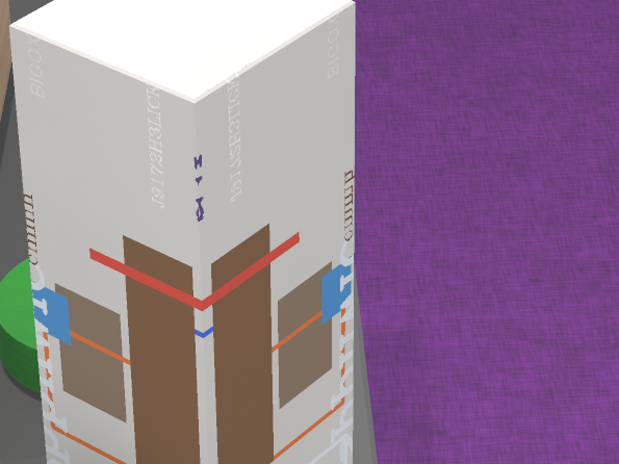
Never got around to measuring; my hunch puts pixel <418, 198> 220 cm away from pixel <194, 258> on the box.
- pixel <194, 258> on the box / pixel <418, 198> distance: 195.4 cm
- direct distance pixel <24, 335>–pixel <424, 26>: 210.9 cm
